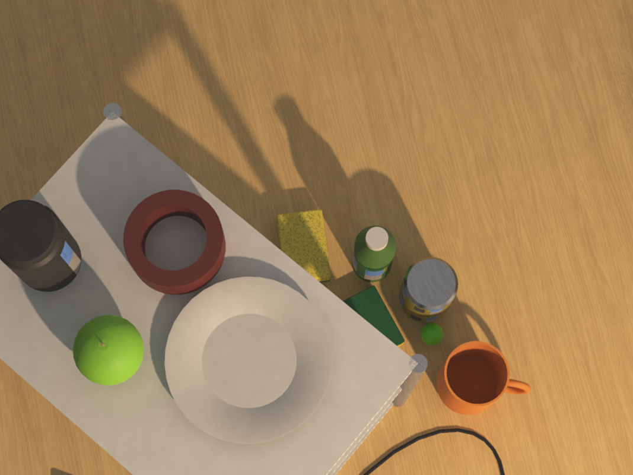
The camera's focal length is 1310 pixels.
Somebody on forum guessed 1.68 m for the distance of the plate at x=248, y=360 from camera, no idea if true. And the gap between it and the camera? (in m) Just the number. 1.5
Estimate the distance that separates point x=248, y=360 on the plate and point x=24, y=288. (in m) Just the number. 0.27
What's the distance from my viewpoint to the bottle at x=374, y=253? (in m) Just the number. 1.77
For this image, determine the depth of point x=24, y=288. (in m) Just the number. 1.52
